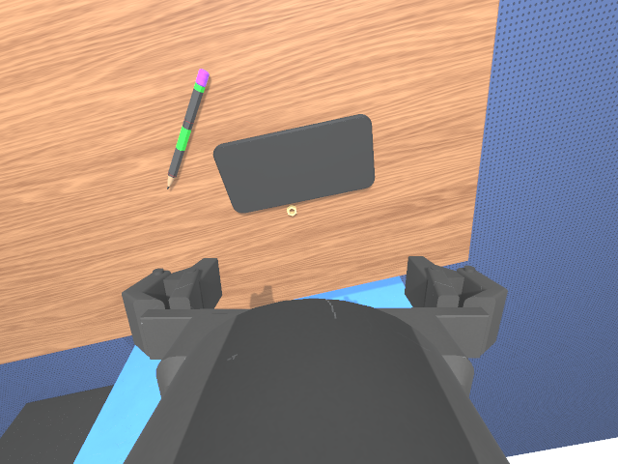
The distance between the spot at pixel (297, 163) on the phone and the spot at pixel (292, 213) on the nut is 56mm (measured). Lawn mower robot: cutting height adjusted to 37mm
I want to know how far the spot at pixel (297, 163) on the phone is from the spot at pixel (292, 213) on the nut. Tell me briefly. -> The answer is 56mm.
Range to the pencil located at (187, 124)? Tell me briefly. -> That's 231mm.
